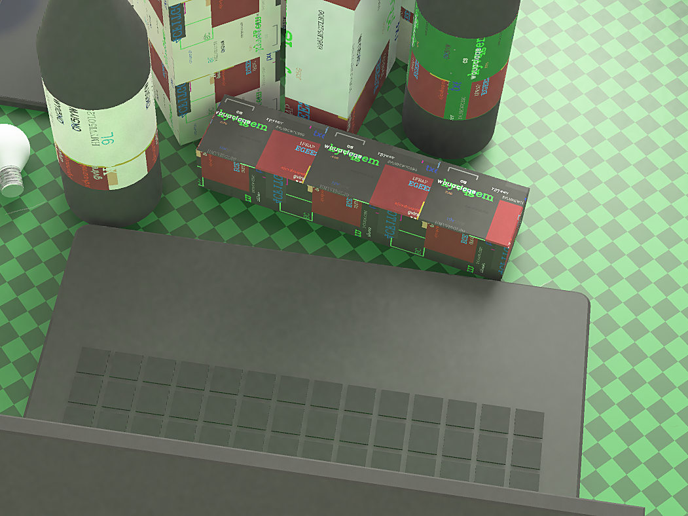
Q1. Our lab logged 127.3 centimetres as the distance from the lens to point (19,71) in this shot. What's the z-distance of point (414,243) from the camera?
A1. 119 centimetres

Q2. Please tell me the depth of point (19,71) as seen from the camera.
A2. 127.3 centimetres

